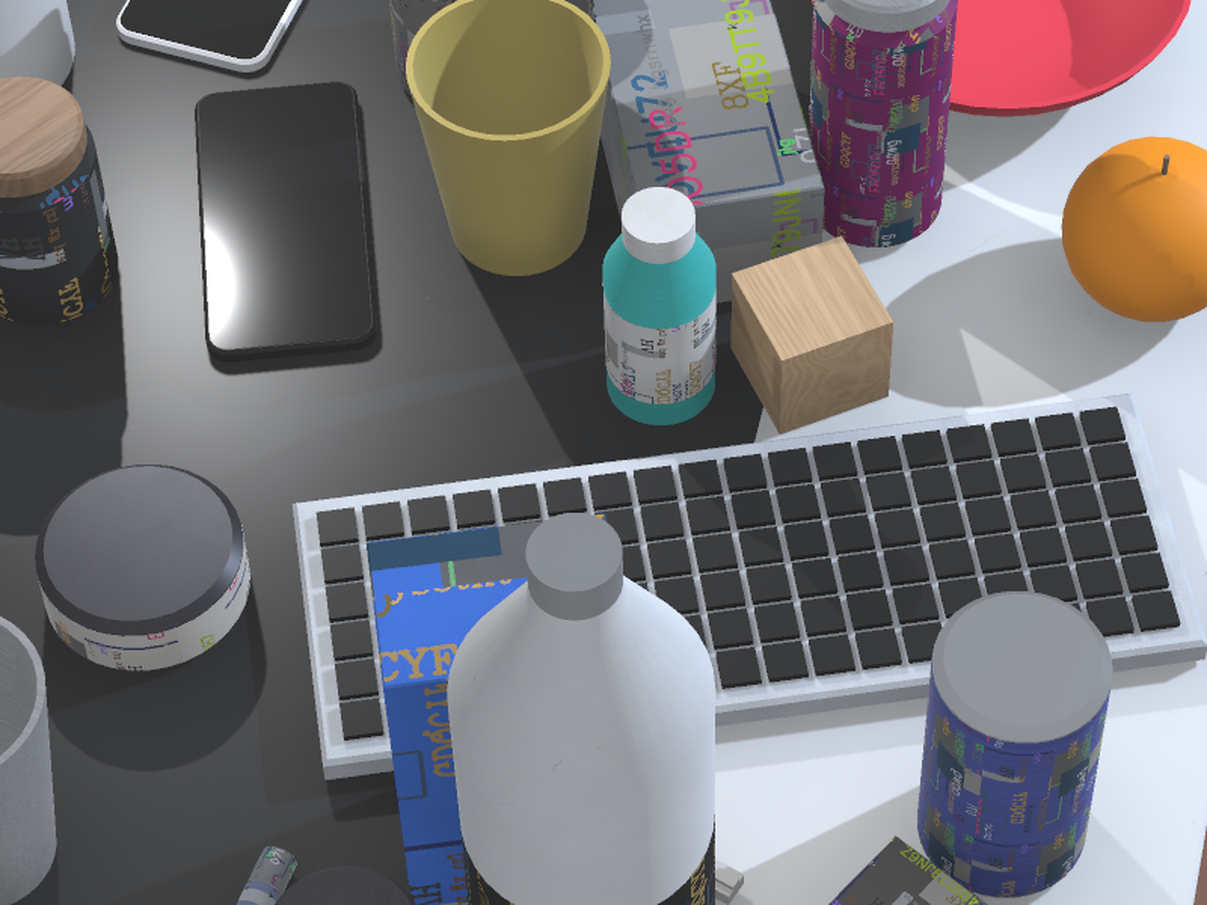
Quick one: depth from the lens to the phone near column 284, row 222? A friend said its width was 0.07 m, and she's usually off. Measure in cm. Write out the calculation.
True size ≈ 7.4 cm
Opposite edges: (200, 228), (367, 214)
Apparent size = √((367 - 200)² + (228 - 214)²) = 168 px
Focal length ≈ 3570 px
Depth = focal length · true size / apparent size = 3570 · 7.4 / 168 = 157.2 cm
